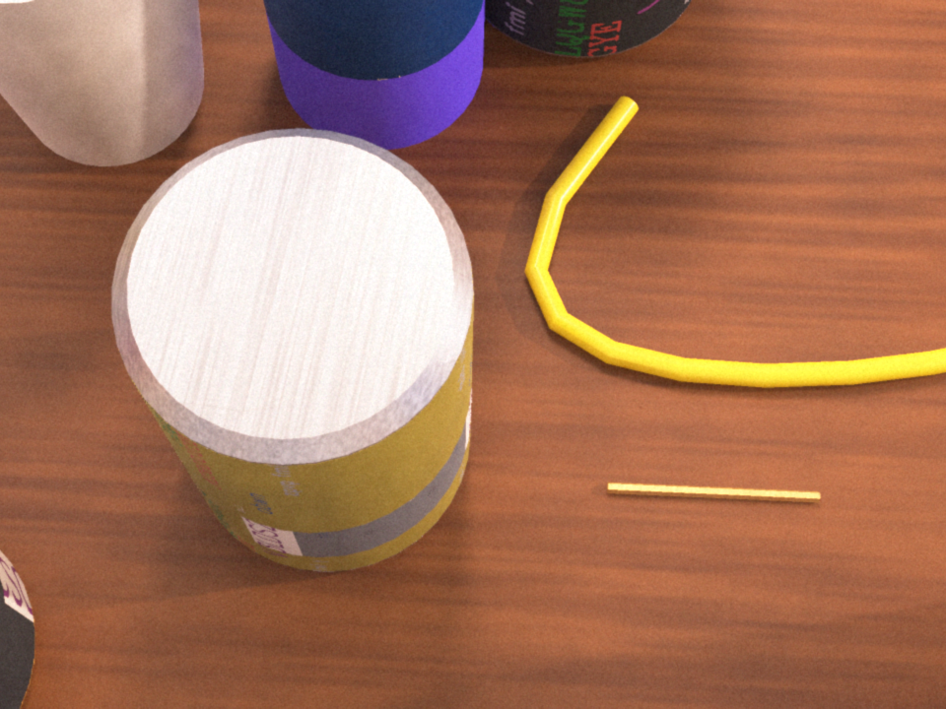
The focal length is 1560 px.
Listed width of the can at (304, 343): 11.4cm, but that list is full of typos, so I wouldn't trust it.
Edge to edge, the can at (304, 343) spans 7.2cm.
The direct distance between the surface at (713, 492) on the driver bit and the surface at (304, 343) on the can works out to 14.5cm.
